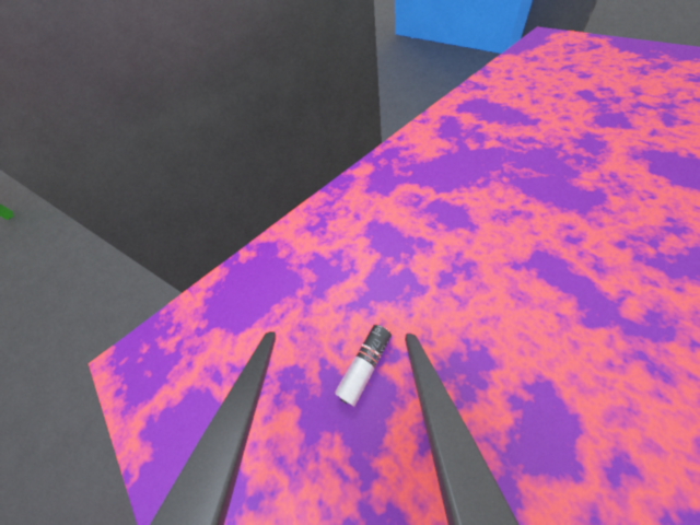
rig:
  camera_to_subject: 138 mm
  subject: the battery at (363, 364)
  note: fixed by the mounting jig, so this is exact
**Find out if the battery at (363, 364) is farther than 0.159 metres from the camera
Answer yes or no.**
No

